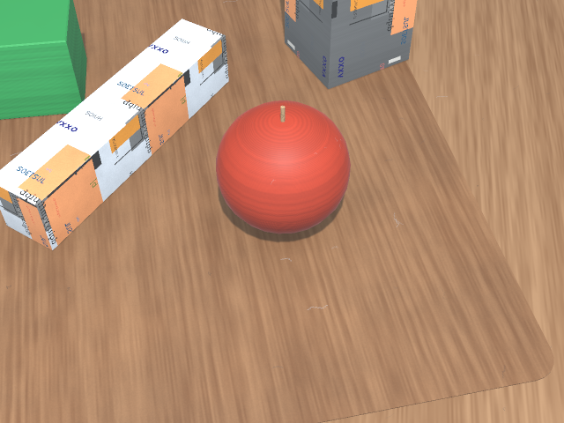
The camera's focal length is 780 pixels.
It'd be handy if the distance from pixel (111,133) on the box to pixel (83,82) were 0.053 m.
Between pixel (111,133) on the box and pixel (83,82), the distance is 0.105 m.
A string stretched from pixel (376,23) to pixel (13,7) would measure 0.253 m.
